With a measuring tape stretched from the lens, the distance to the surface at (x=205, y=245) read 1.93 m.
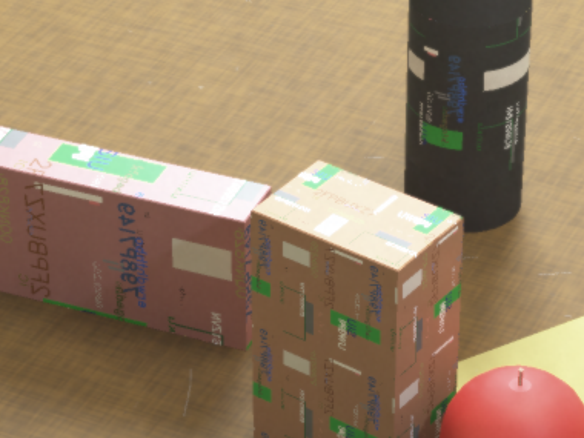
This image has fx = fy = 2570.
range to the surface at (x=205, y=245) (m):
1.93
